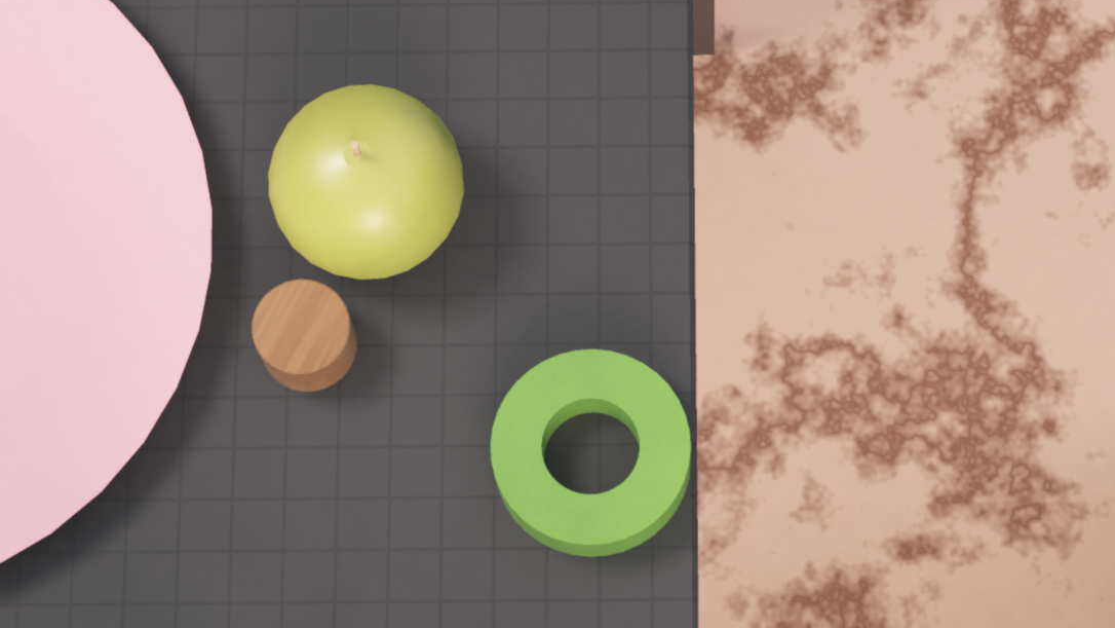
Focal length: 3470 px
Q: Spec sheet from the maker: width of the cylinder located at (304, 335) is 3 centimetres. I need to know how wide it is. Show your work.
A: Real span: about 3.0 cm (from the question)
No estimate is needed, so the answer is 3.0 cm.
